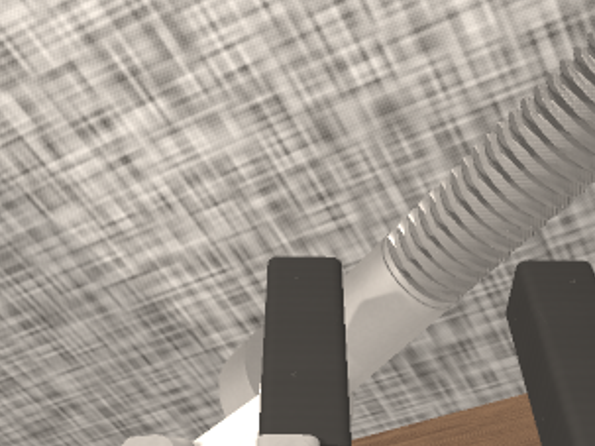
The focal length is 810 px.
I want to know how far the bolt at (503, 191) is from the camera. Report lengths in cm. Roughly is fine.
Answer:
12cm
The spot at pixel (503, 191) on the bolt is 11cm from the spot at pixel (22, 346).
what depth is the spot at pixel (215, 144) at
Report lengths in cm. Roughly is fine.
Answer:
14cm
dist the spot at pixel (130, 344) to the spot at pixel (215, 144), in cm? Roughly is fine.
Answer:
6cm
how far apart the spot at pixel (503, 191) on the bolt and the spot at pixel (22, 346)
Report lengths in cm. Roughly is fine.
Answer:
11cm
